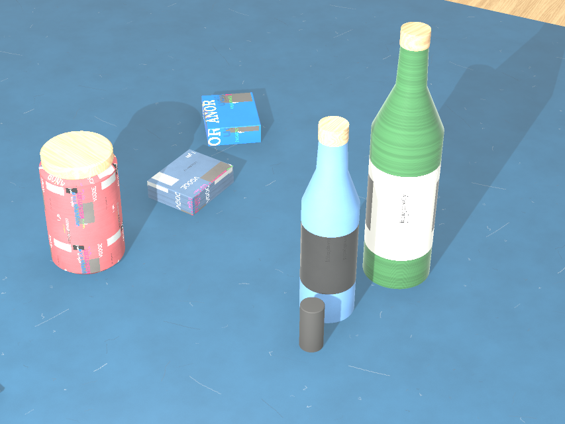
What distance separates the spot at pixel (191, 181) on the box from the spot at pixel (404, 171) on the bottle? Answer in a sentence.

The spot at pixel (191, 181) on the box and the spot at pixel (404, 171) on the bottle are 0.318 m apart.

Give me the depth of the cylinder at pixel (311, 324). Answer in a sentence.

In camera coordinates, the cylinder at pixel (311, 324) has a depth of 1.172 m.

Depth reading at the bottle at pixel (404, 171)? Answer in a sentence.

The camera is separated from the bottle at pixel (404, 171) by 1.188 m.

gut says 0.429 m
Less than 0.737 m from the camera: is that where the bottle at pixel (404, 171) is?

no

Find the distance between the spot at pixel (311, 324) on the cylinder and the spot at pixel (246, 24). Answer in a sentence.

The direct distance between the spot at pixel (311, 324) on the cylinder and the spot at pixel (246, 24) works out to 0.753 m.

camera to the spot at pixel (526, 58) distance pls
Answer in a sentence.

The spot at pixel (526, 58) has a depth from the camera of 1.716 m.

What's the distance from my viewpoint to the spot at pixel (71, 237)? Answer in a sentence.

The camera sees the spot at pixel (71, 237) at a depth of 1.26 m.

